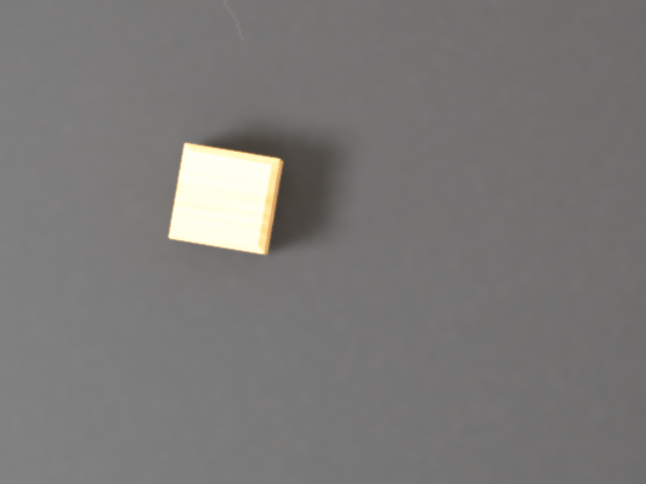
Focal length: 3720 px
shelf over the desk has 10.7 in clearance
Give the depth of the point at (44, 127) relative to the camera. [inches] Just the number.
31.6
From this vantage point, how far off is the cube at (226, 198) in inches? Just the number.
30.8
